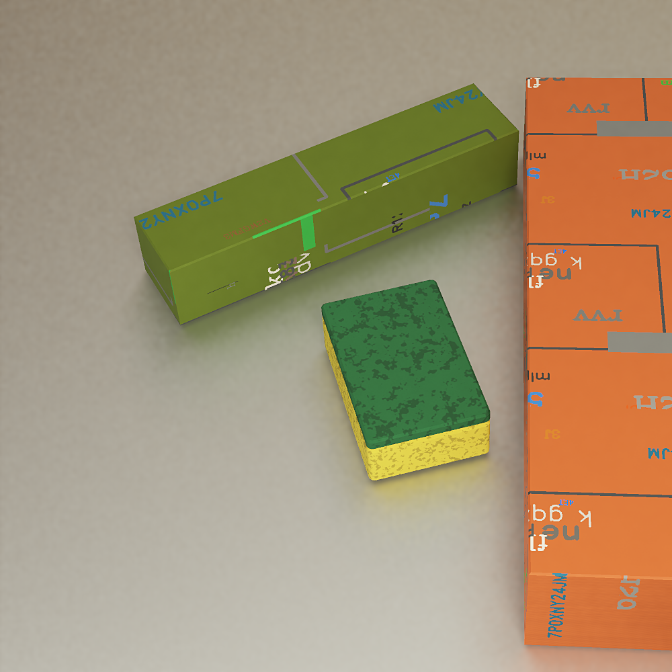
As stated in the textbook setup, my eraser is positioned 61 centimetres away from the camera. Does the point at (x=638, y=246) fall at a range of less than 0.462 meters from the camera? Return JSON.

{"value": false}

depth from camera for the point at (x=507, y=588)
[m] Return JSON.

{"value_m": 0.647}

